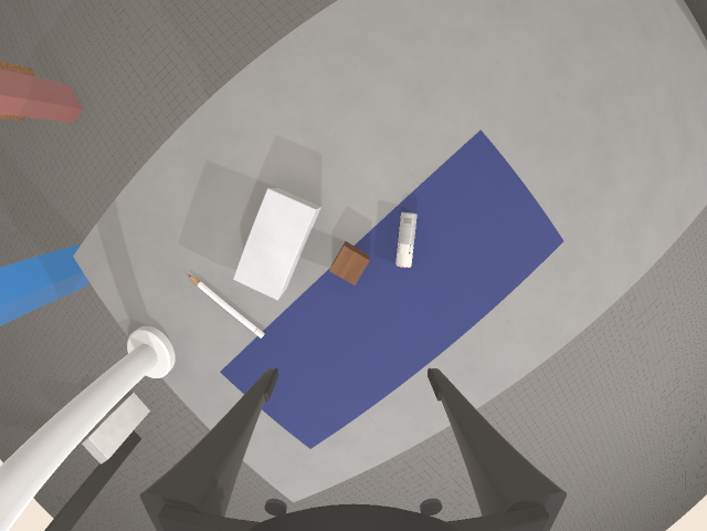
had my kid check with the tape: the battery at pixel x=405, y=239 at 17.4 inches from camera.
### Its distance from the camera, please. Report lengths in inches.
17.4 inches

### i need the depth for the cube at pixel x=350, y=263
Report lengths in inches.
17.1 inches

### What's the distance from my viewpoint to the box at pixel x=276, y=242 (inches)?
16.3 inches

